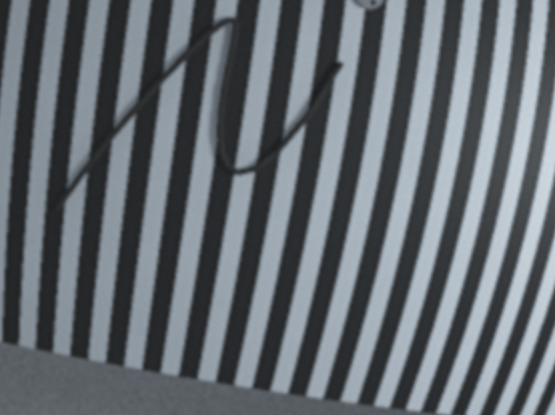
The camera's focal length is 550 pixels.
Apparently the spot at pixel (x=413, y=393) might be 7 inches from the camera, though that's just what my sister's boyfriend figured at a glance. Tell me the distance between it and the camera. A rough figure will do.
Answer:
about 18 inches
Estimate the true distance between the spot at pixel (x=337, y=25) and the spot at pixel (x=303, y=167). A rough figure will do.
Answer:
about 4 inches
